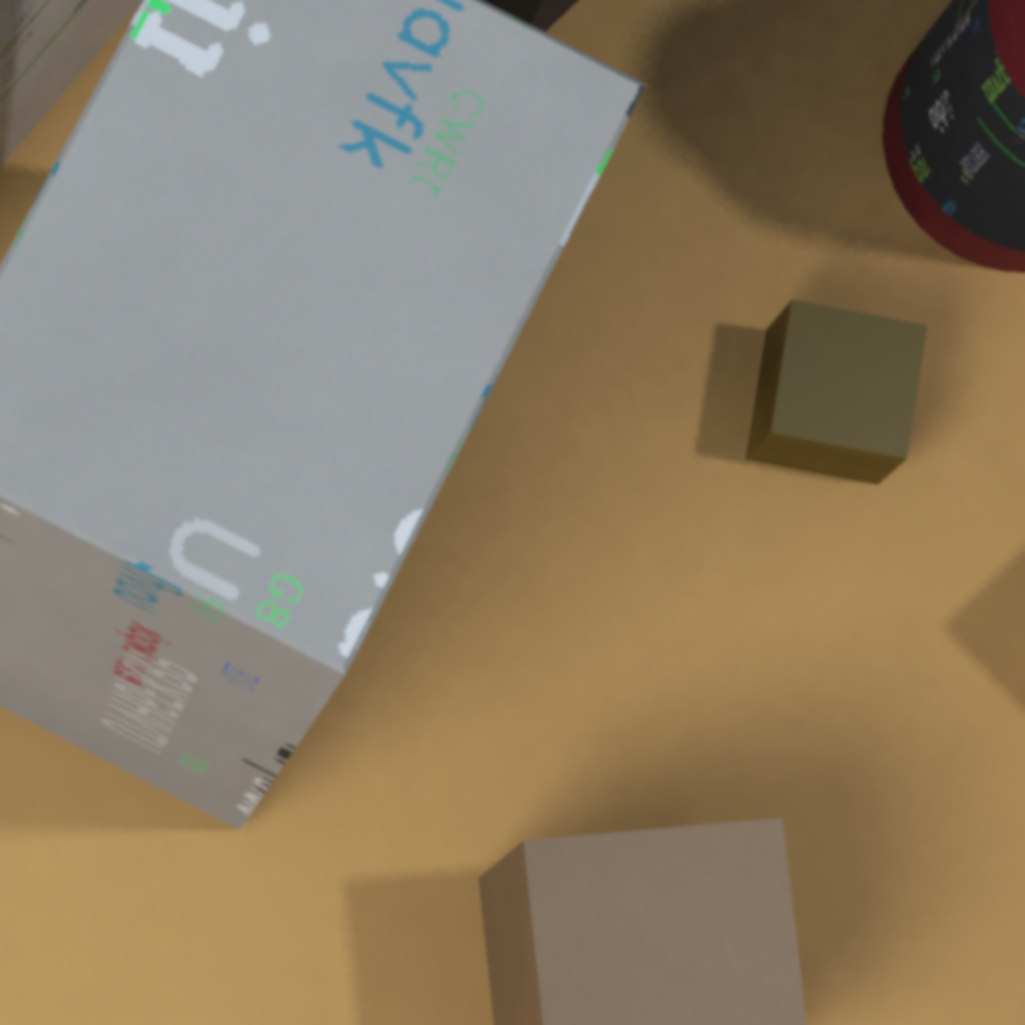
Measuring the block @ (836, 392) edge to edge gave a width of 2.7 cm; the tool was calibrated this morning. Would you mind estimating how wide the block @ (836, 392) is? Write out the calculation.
Actual span = 2.7 cm (from the question)
No estimate is needed, so the answer is 2.7 cm.
